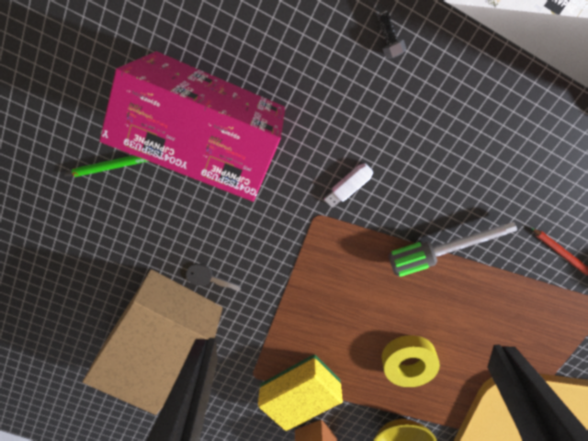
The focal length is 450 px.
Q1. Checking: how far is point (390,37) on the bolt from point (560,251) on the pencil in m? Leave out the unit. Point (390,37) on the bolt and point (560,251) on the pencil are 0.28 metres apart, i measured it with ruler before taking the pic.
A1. 0.28

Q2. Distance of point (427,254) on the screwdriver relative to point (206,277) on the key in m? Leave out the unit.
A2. 0.23

